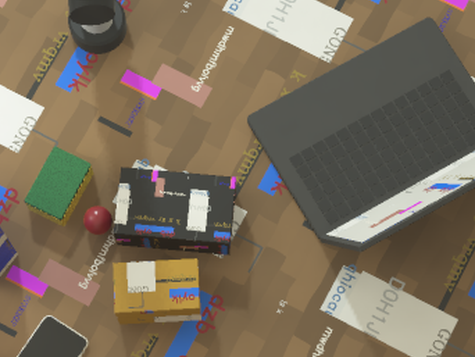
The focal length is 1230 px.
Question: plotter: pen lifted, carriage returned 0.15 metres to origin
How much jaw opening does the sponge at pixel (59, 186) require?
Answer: 0.06 metres

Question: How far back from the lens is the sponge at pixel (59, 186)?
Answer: 1.68 metres

